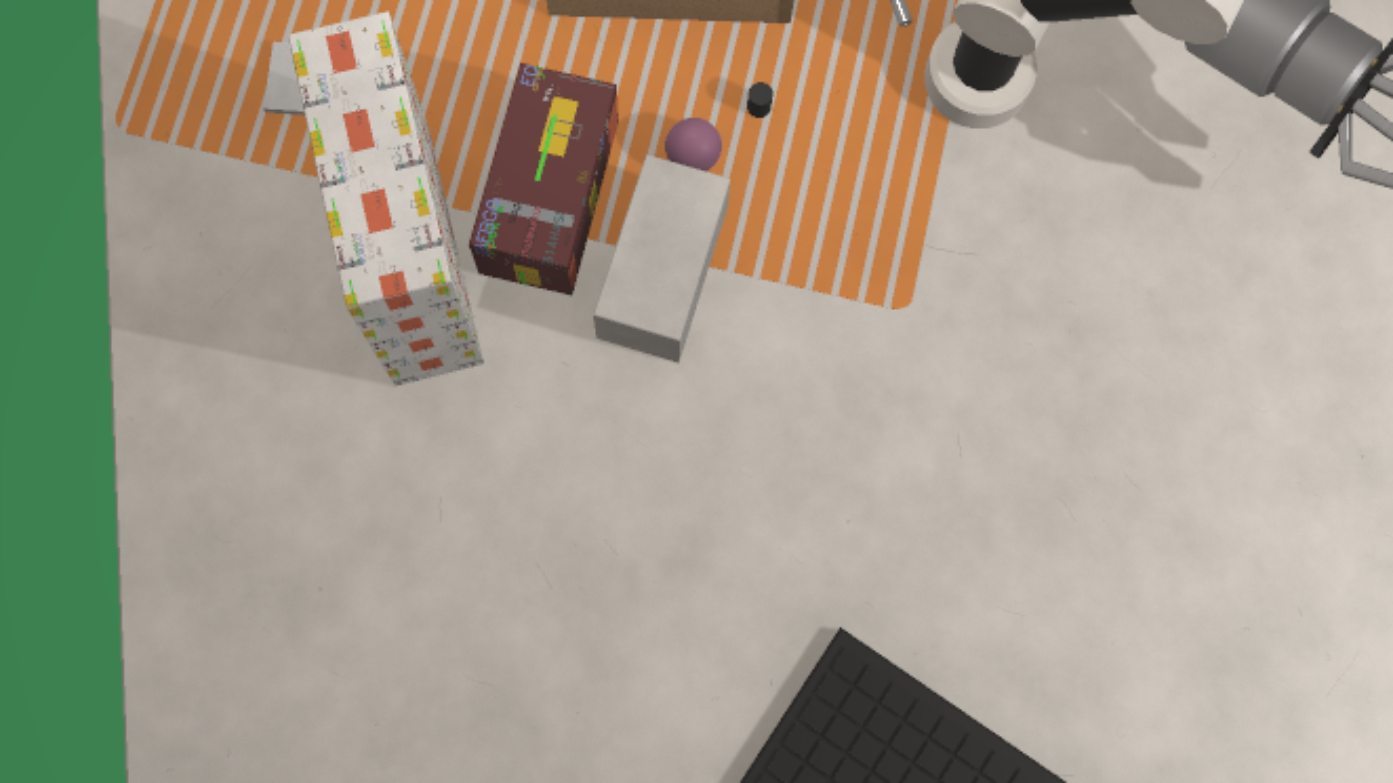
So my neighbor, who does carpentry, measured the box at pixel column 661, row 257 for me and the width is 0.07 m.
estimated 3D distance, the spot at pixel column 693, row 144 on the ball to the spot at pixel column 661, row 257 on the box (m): 0.11
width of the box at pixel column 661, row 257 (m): 0.07
